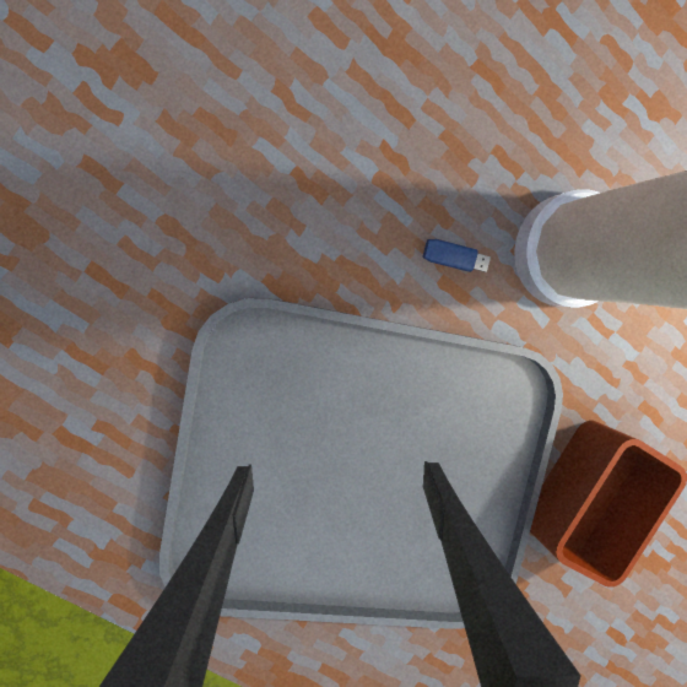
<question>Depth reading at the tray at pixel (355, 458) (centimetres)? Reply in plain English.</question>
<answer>Relative to the camera, the tray at pixel (355, 458) sits at a depth of 33.8 centimetres.</answer>
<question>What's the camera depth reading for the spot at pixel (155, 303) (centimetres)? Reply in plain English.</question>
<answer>The spot at pixel (155, 303) is at a depth of 30.1 centimetres.</answer>
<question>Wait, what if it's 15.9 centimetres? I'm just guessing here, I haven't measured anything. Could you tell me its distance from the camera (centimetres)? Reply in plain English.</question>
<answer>The camera sees the spot at pixel (155, 303) at a depth of 30.1 centimetres.</answer>
